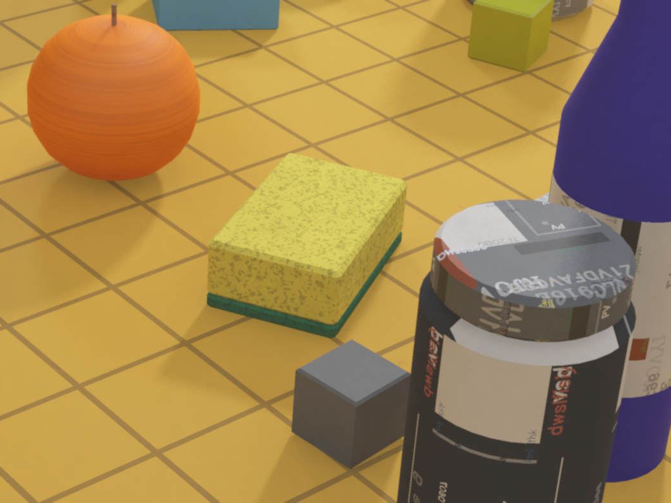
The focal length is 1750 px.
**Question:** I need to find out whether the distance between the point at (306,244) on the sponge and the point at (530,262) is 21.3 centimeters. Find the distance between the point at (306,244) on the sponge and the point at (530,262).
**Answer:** 23.9 centimeters

